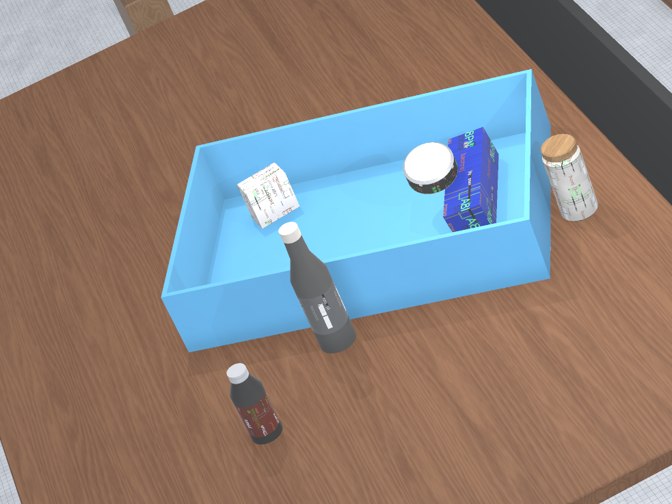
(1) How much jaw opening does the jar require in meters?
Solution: 0.06 m.
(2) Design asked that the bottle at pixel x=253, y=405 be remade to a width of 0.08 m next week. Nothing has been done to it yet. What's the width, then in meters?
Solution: 0.05 m.
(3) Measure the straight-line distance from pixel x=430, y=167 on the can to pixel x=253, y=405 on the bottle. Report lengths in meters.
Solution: 0.52 m.
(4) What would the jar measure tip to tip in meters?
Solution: 0.14 m.
